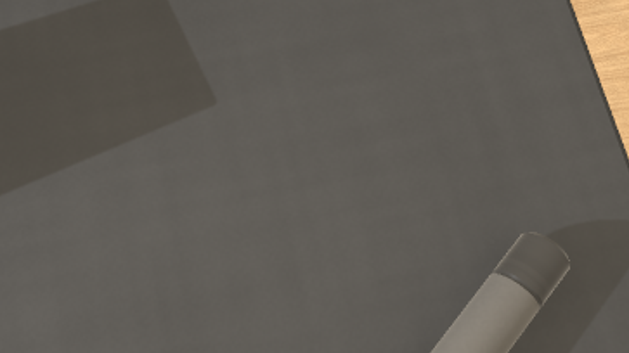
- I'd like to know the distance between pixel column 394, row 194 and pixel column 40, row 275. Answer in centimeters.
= 7
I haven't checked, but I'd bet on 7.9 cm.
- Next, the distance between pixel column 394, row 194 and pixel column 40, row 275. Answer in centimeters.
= 7
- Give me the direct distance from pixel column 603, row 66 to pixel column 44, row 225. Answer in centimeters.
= 122.2
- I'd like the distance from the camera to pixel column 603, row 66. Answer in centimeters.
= 122.4
